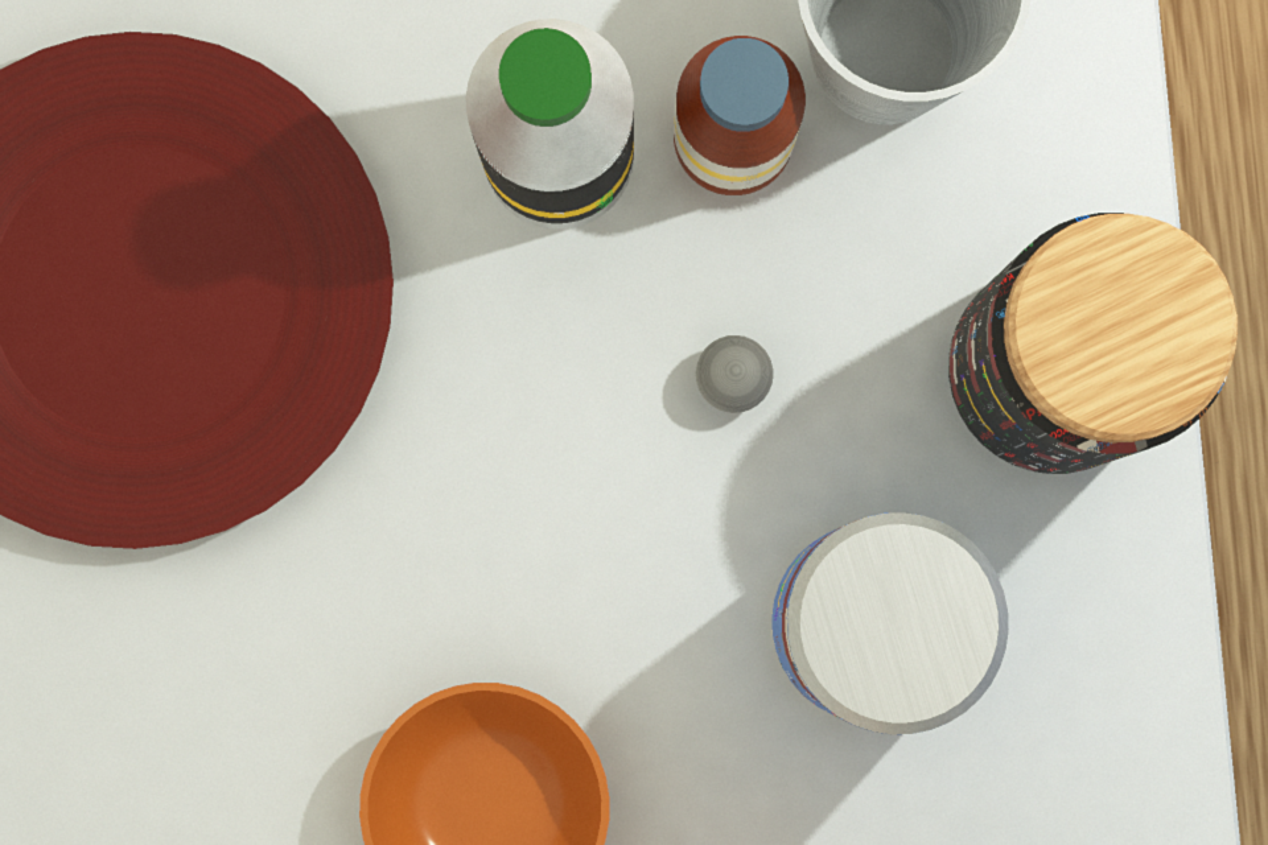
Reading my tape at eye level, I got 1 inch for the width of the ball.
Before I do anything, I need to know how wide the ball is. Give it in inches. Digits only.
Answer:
1
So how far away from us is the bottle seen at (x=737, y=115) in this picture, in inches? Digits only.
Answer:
31.6
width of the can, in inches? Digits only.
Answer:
2.9
